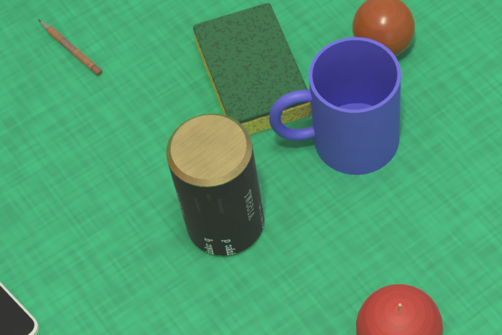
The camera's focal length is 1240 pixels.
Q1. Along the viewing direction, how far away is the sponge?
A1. About 1101 mm

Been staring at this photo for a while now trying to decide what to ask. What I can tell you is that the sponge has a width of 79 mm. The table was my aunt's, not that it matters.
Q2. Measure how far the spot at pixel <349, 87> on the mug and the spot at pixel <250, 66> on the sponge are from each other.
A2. About 94 mm

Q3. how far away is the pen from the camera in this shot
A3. About 1180 mm

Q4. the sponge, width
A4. 79 mm

